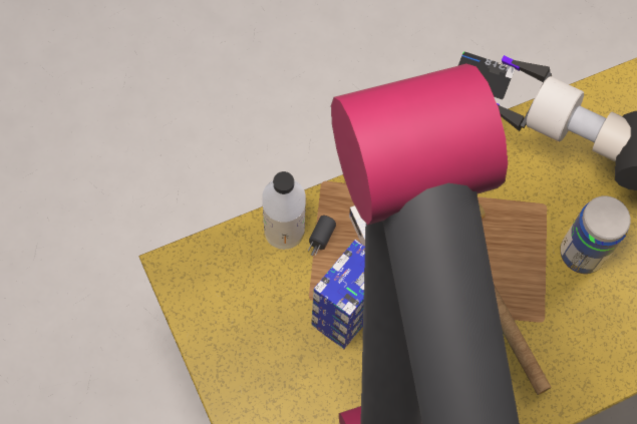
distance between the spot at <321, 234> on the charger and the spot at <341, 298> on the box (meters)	0.21
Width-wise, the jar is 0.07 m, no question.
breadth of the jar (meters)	0.07
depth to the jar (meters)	1.5
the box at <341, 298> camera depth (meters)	1.4
